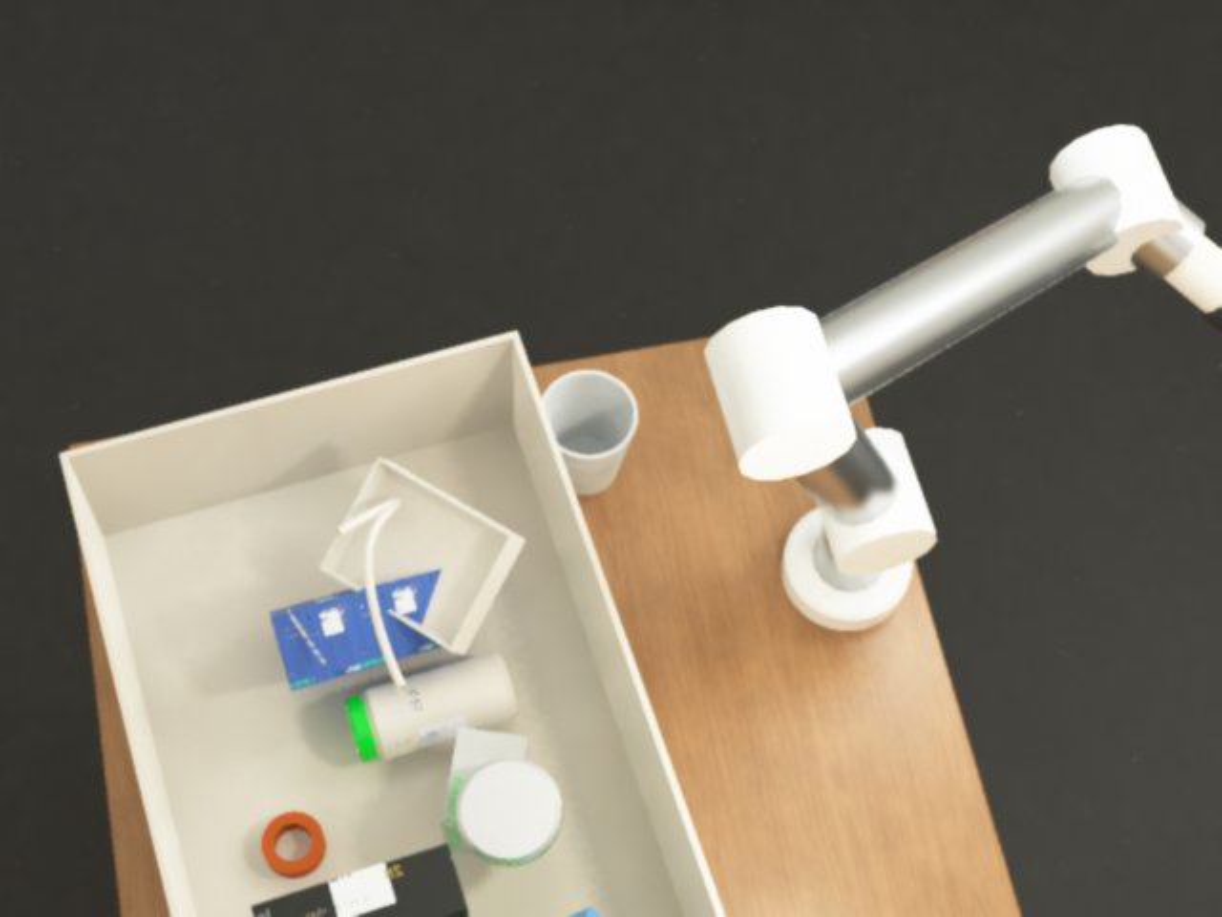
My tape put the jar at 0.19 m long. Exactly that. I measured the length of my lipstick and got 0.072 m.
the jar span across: 0.08 m
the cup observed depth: 2.63 m
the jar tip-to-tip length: 0.19 m
